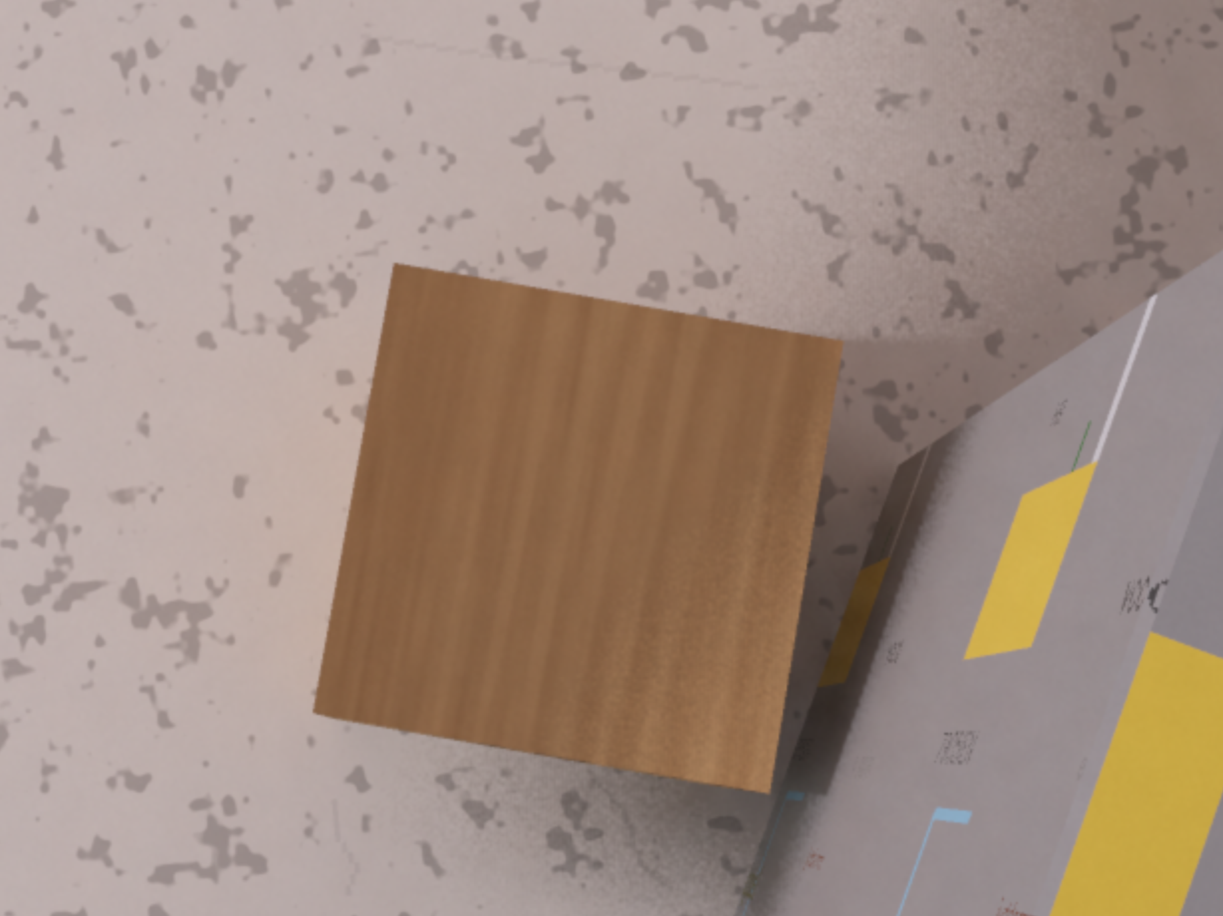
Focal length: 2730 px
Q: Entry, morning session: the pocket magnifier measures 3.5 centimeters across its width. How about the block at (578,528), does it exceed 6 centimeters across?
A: No.
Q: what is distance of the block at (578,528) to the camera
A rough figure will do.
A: About 27 centimeters.
